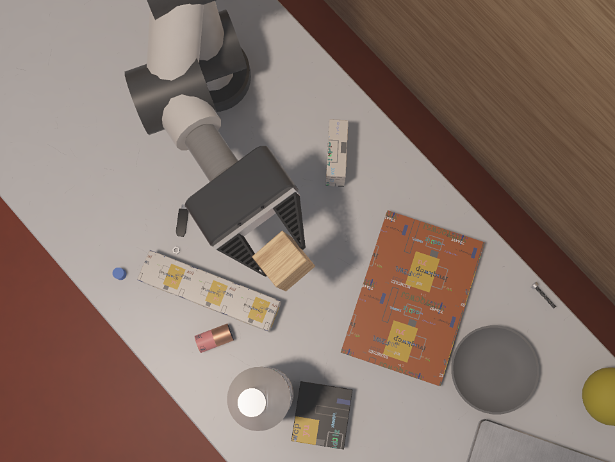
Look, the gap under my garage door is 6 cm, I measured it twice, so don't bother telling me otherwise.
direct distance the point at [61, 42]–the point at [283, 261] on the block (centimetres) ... 57.1
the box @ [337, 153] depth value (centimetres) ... 119.4
